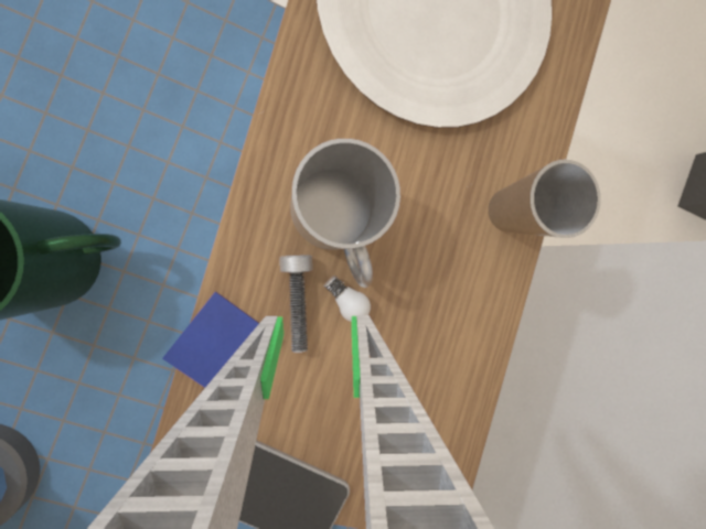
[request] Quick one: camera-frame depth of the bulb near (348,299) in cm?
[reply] 37
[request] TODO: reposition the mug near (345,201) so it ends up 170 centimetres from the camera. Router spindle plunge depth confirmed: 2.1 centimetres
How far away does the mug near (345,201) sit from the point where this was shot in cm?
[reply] 39
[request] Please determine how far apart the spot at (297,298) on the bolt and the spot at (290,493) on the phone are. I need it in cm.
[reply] 19
